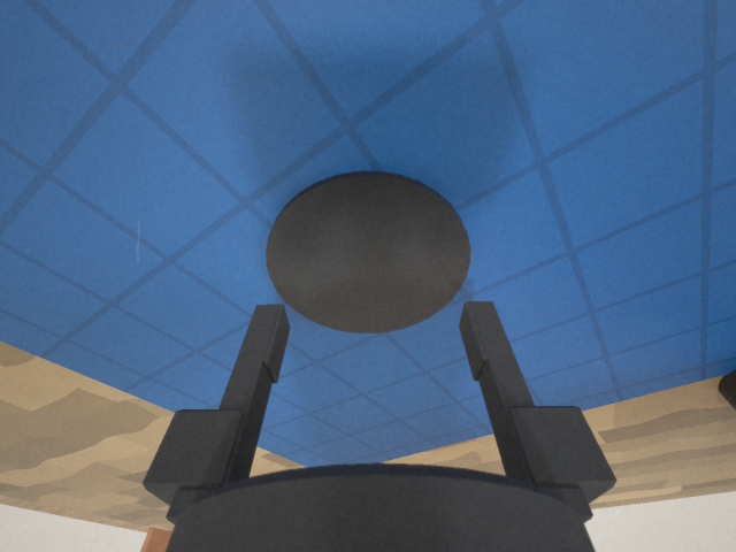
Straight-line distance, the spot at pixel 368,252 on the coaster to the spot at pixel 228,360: 0.117 m.
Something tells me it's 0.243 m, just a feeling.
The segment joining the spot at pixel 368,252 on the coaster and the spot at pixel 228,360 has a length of 0.117 m.
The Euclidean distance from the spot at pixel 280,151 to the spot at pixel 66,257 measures 0.108 m.
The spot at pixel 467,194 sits 0.12 m from the camera.
